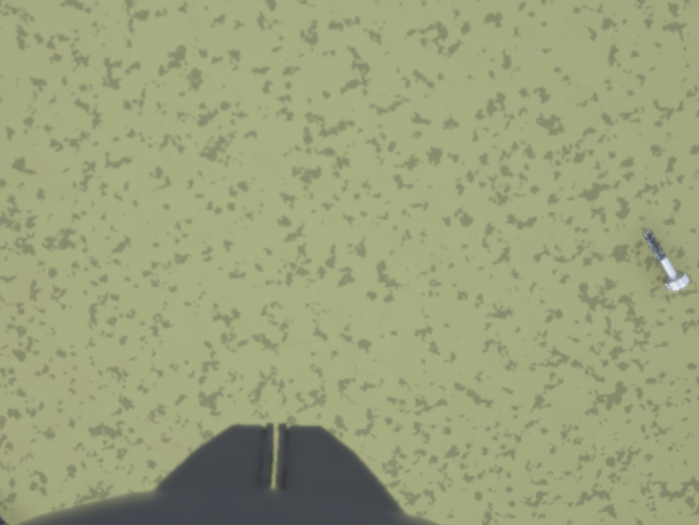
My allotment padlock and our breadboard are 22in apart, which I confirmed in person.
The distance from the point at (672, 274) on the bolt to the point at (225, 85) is 6in.
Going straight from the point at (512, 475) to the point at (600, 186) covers 4in.
